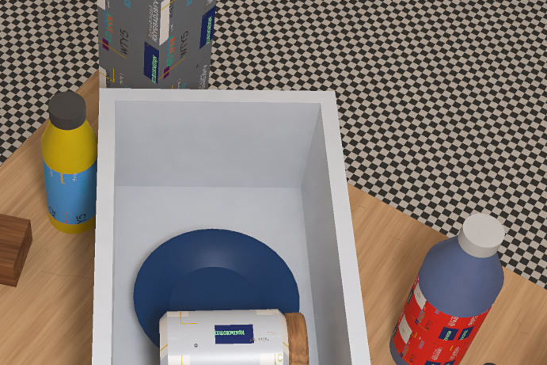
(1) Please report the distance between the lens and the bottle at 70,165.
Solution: It's 0.883 metres away.
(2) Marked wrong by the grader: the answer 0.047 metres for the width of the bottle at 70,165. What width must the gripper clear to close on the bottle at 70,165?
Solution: It measures about 0.045 metres.
